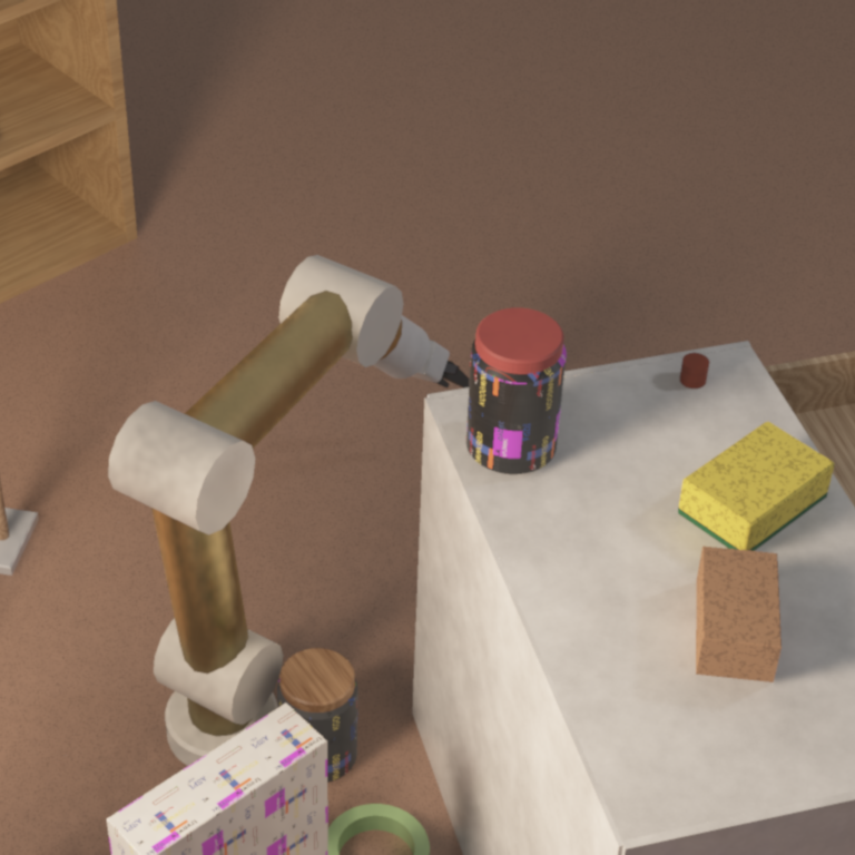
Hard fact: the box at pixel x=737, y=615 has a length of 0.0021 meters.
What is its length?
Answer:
That 0.0021 meters doesn't fit this picture. I'd estimate 0.11 meters.
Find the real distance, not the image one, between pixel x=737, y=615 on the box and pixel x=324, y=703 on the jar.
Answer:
0.53 meters
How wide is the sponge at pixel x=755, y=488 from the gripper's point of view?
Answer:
0.08 meters
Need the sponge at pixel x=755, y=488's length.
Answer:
0.12 meters
